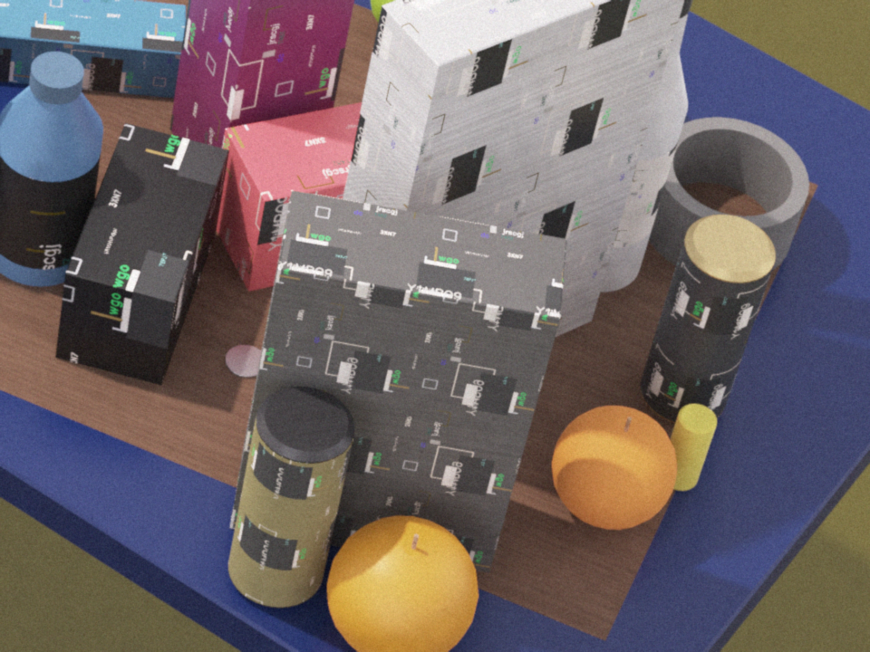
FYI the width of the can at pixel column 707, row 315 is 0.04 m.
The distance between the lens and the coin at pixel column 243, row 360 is 1.54 m.
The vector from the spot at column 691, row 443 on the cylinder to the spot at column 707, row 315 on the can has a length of 0.06 m.
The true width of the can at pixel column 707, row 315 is 0.04 m.
